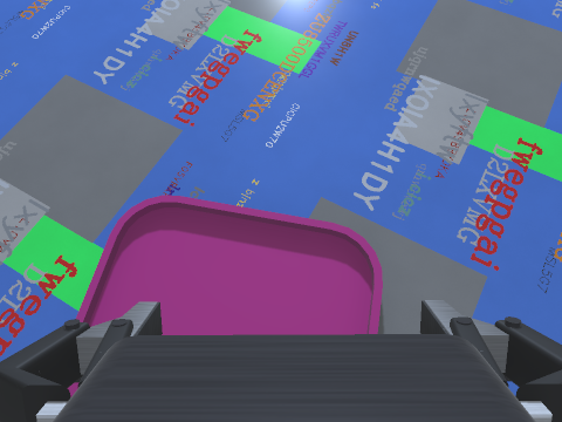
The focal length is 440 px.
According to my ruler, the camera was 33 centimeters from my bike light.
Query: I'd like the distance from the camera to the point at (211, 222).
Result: around 28 centimeters
